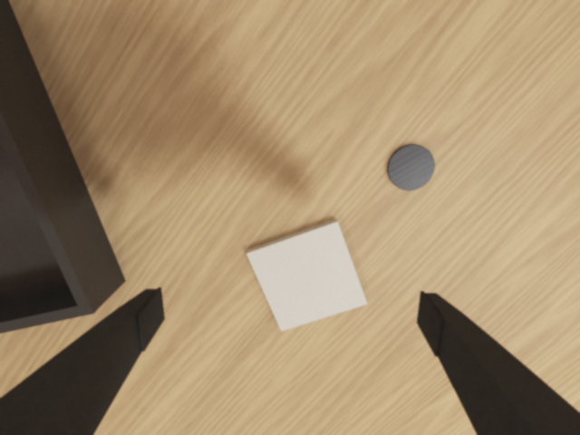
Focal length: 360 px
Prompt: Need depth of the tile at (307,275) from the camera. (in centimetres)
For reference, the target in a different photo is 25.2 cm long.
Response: 18 cm

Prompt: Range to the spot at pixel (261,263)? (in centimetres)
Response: 17.9 cm

